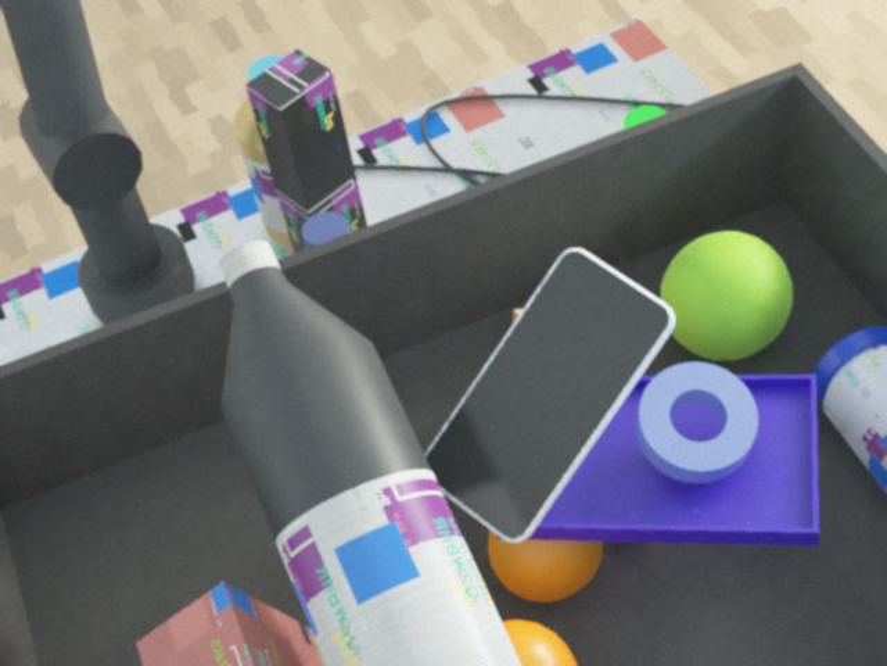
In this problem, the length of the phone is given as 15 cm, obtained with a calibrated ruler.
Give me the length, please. 15 cm.
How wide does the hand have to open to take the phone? 7.3 cm.
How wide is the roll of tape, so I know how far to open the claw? 6.3 cm.
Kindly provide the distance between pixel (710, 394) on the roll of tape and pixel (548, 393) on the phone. 9.2 cm.
